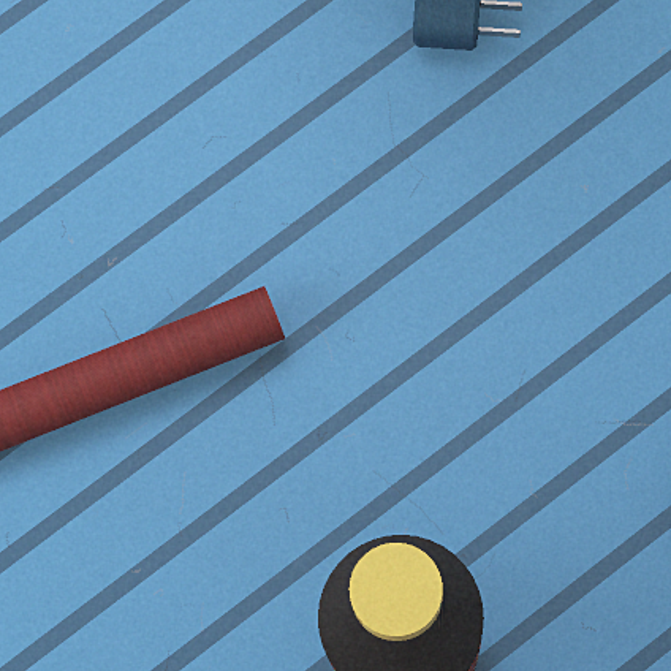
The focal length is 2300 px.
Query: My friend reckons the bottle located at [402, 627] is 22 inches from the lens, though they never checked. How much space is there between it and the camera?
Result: 29.1 inches.
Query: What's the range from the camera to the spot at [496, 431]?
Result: 38.8 inches.
